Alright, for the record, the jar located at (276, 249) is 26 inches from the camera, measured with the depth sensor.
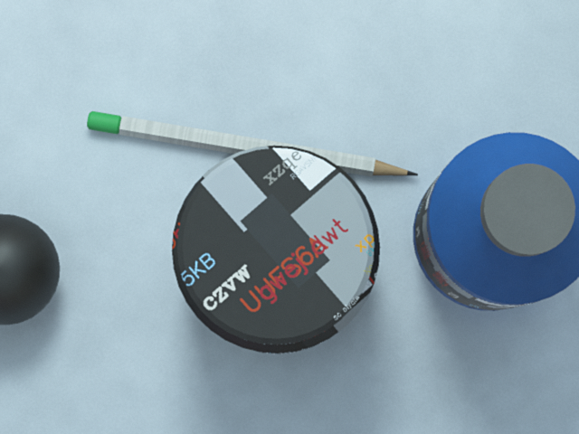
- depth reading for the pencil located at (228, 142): 29.7 inches
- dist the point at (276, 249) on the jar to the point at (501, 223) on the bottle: 3.2 inches
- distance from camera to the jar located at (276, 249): 26 inches
